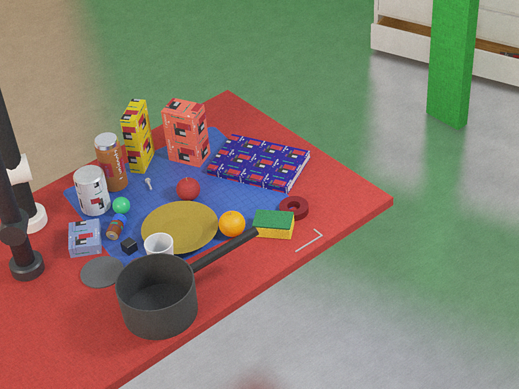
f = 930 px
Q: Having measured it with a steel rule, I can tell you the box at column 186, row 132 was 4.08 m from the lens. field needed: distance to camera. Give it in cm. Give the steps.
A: Depth: about 408.0 cm, as given
No estimate is needed, so the answer is 408.0 cm.
